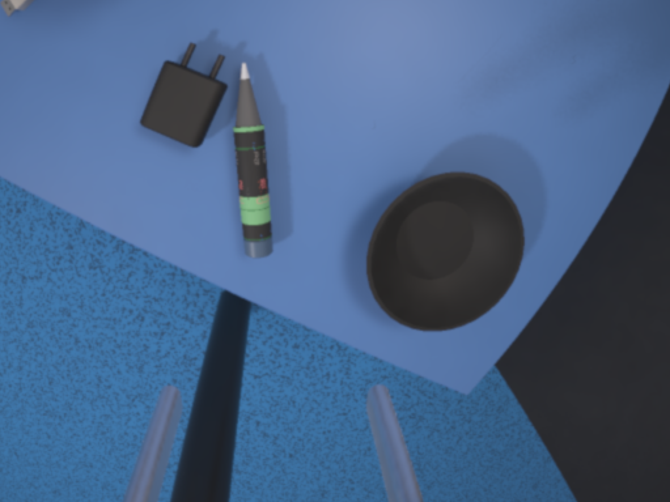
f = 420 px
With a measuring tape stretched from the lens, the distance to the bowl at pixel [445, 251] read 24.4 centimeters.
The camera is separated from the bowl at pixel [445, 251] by 24.4 centimeters.
